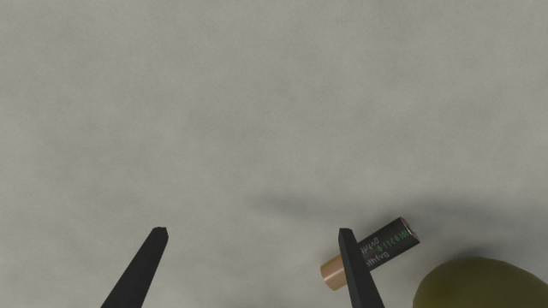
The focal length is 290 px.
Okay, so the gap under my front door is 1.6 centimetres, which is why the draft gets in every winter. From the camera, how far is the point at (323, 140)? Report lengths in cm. Roughly 12.2 centimetres
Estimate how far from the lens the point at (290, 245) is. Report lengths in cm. Roughly 15.2 centimetres
